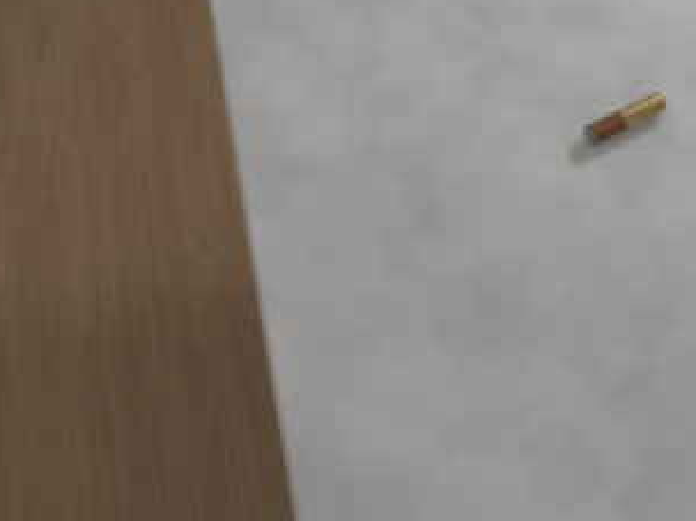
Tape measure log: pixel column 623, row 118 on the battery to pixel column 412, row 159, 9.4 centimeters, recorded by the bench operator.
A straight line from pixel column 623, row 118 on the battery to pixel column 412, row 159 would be 9.4 centimeters long.
